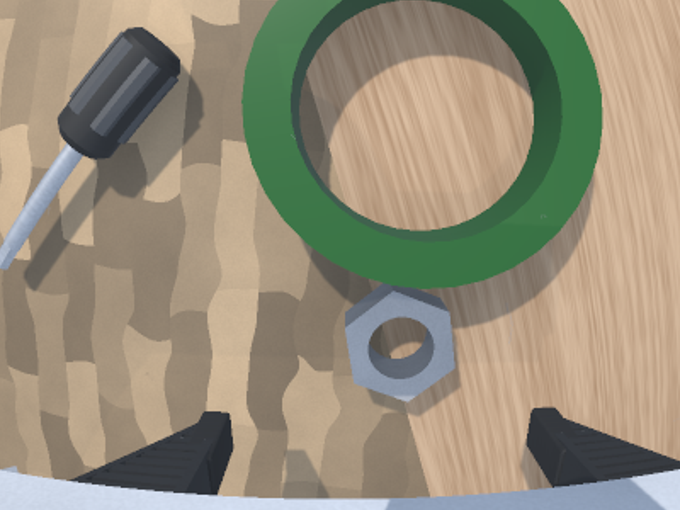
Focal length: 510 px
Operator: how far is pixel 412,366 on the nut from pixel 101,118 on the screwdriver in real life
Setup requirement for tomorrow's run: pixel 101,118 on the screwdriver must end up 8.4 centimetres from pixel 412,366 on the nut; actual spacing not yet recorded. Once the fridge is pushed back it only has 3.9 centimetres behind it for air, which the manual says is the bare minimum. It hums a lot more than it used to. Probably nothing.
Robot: From pixel 101,118 on the screwdriver to pixel 412,366 on the nut it is 12.5 centimetres.
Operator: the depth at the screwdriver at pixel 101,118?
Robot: Along the camera's viewing axis, the screwdriver at pixel 101,118 is 13.8 centimetres out.
